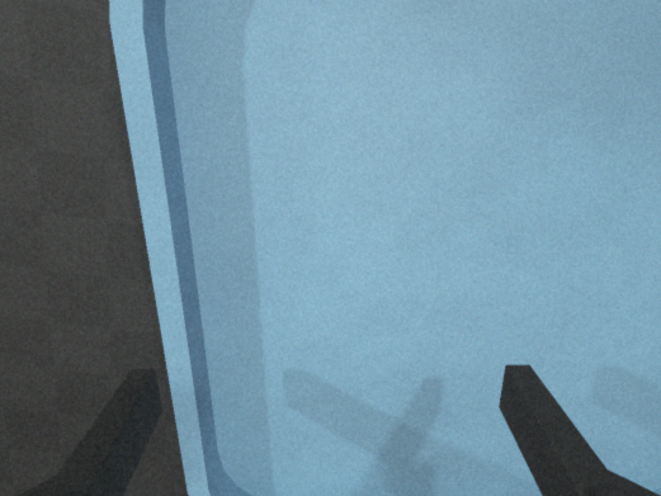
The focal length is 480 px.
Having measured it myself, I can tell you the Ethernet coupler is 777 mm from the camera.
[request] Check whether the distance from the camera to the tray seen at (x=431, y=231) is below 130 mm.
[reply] No
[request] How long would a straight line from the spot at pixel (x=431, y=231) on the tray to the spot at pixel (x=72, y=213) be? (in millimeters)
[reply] 119 mm
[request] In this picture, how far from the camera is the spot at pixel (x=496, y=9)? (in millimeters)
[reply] 138 mm
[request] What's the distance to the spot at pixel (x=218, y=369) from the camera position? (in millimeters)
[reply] 180 mm
